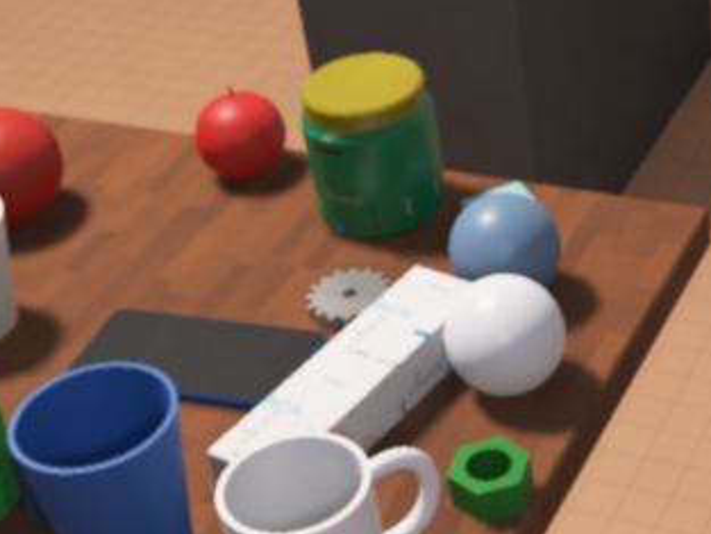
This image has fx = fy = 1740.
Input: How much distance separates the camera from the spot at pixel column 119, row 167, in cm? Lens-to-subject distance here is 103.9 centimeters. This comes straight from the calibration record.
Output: 103.9 cm from the camera.
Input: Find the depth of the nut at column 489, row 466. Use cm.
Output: The depth is 75.8 cm.
